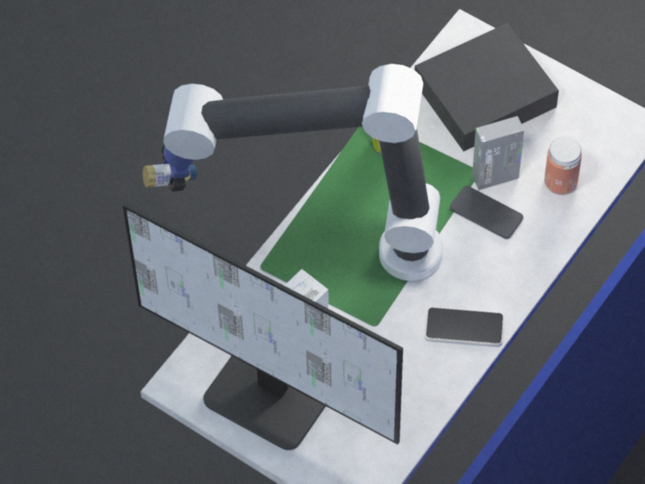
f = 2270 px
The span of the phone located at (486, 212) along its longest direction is 0.15 meters.
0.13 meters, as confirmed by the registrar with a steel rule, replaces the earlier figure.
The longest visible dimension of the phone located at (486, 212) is 0.13 meters.
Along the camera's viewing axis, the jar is 4.17 meters out.
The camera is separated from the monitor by 3.84 meters.
